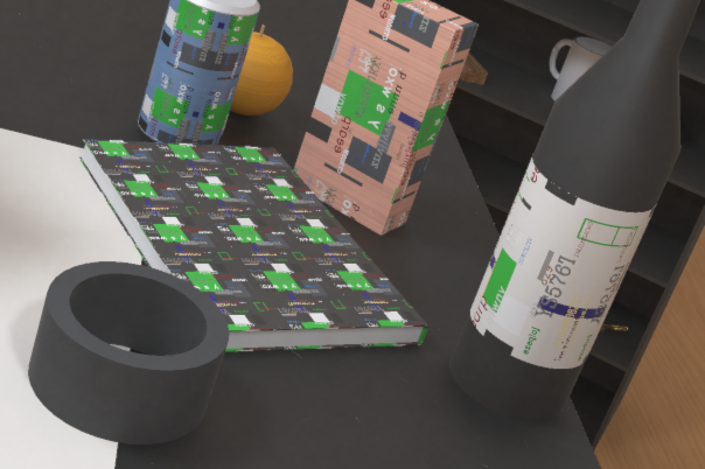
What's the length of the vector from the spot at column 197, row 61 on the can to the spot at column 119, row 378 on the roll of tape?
36.1 centimetres.
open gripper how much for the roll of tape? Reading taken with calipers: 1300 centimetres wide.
It looks closer to 9.7 centimetres, so I'd double-check that 1300 centimetres.
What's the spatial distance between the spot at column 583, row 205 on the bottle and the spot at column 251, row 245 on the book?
22.9 centimetres.
